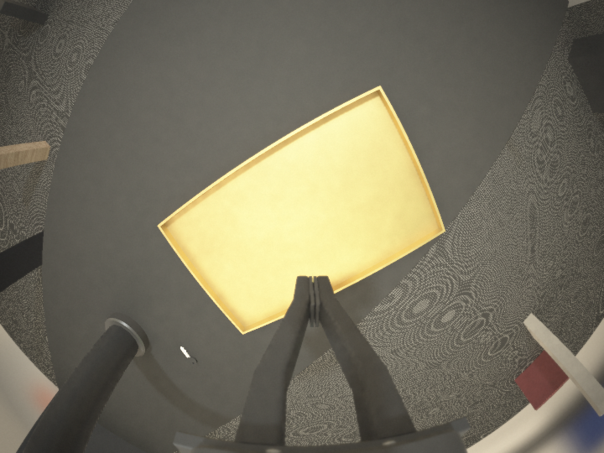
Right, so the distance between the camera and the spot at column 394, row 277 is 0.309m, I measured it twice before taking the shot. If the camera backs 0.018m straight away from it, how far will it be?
0.327m

